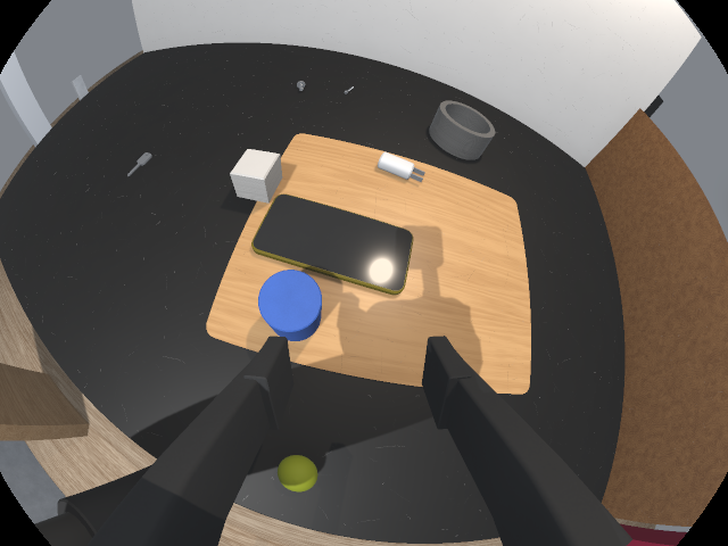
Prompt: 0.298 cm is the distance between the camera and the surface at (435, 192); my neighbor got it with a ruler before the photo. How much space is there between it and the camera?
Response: 0.298 cm can't be right. It looks like about 0.298 m.

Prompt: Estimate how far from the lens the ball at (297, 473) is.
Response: around 0.138 m

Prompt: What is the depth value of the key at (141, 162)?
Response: around 0.244 m

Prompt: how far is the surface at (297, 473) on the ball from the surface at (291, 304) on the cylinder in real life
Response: around 0.123 m

